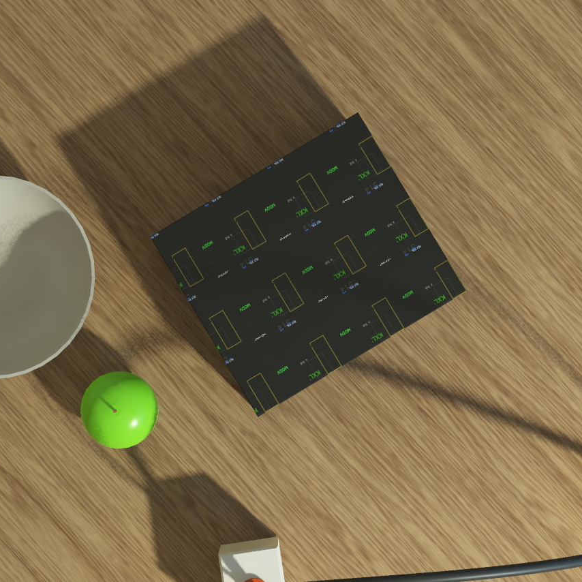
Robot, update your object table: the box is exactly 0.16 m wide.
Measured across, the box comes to 0.16 m.
